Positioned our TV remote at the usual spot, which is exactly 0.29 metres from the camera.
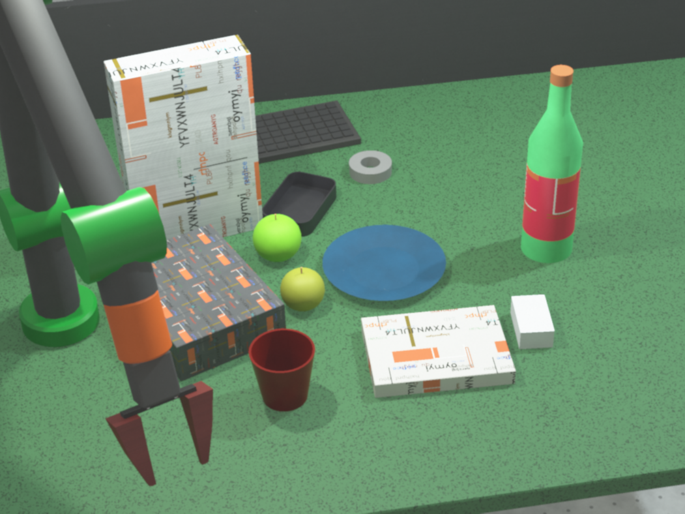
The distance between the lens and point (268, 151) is 2.18 metres.
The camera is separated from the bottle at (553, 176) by 1.86 metres.
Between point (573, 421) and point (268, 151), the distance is 0.75 metres.
